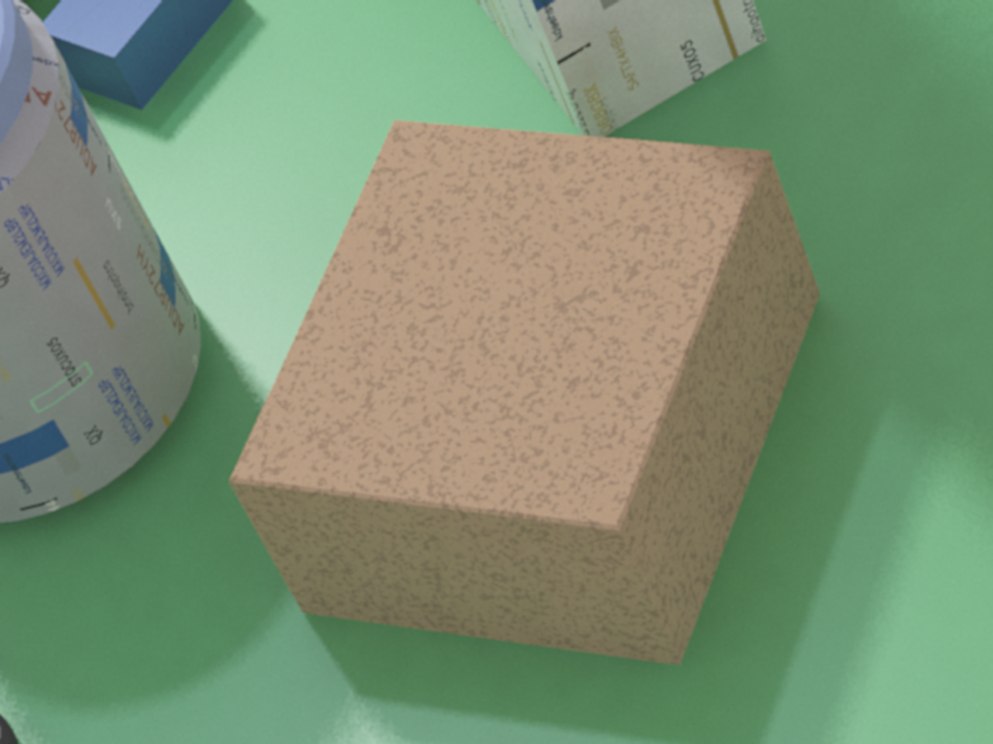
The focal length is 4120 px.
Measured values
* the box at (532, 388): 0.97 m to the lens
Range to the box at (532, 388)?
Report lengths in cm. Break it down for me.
Distance = 97.0 cm (from the question)
There's nothing to calculate: the depth is 97.0 cm.
